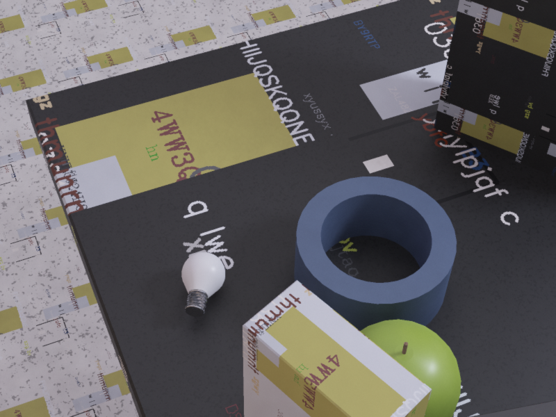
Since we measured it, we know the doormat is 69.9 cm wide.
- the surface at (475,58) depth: 73.9 cm
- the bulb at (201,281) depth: 68.3 cm
